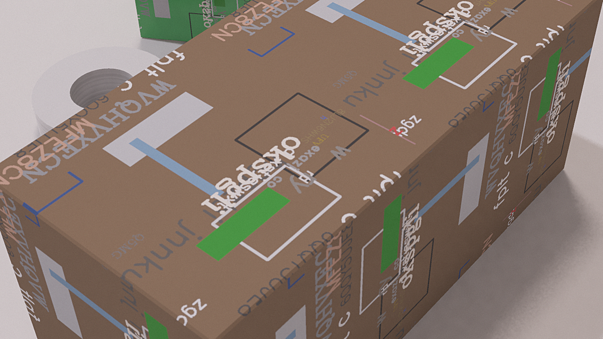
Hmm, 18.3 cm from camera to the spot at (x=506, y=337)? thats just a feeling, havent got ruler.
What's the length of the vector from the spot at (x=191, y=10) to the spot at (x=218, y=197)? approximately 22.9 cm
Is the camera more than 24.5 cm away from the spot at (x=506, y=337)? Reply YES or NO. YES
